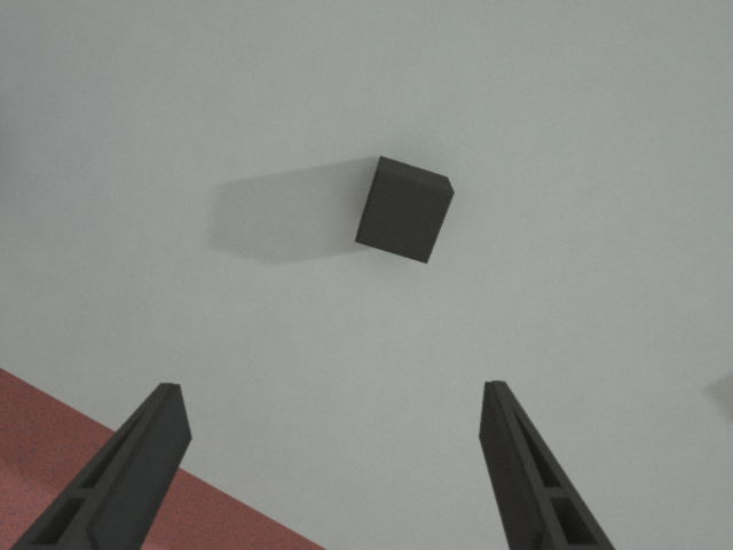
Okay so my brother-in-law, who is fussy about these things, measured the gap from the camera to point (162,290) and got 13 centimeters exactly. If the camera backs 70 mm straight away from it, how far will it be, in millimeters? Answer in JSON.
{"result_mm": 200}
